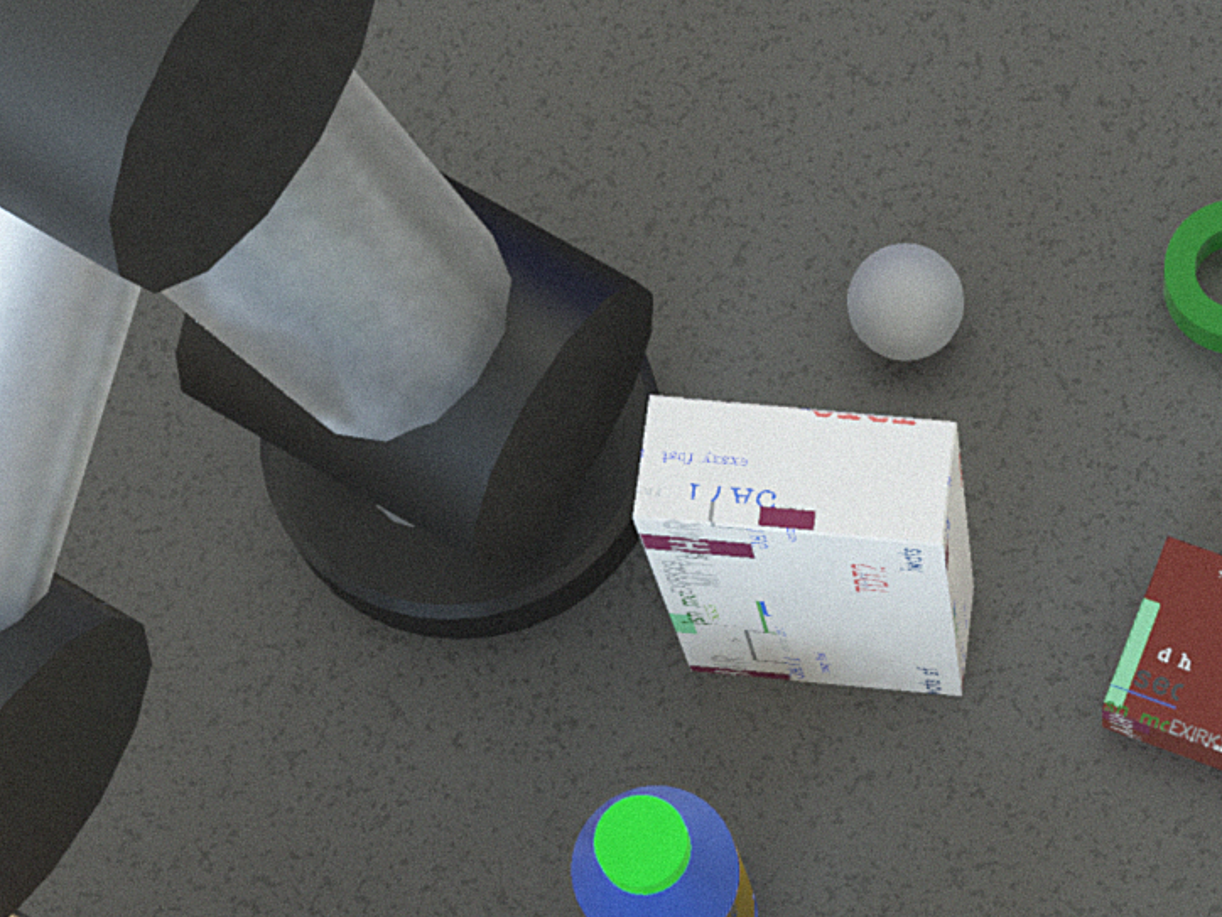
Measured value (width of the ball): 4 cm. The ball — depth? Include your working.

Actual size ≈ 4.0 cm (from the question)
Edge pixels: (854, 276), (956, 327)
Size in pixels = sqrt((956 - 854)^2 + (327 - 276)^2) = 114 px
Focal length ≈ 3890 px
Distance = focal length * actual size / size in pixels = 3890 * 4.0 / 114 = 136.5 cm
